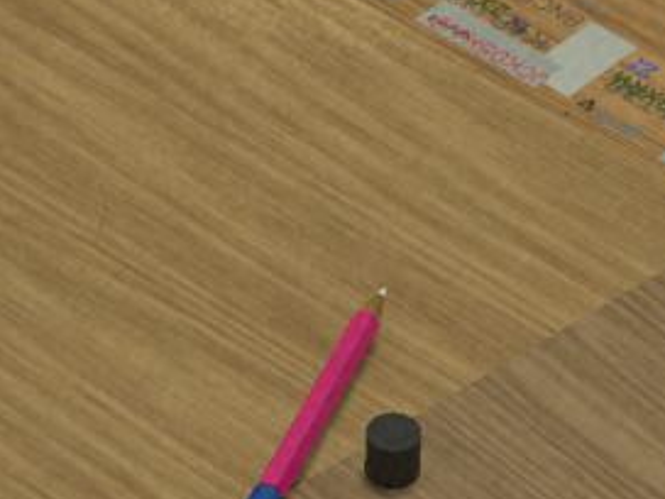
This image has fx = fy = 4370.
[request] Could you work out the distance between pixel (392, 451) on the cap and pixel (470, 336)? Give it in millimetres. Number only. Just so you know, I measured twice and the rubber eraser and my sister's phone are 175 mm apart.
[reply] 71
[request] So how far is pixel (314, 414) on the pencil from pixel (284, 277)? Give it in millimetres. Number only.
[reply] 70
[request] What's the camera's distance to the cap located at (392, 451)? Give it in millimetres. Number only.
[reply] 1196
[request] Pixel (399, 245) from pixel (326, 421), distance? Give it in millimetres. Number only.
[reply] 86
